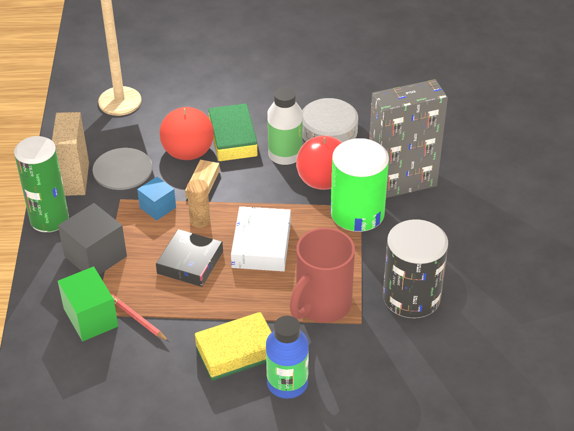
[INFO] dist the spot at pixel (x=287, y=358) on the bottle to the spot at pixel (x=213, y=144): 0.47 m
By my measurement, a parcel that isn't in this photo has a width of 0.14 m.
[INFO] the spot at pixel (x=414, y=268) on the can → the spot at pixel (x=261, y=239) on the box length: 0.23 m
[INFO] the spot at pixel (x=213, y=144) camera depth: 1.68 m
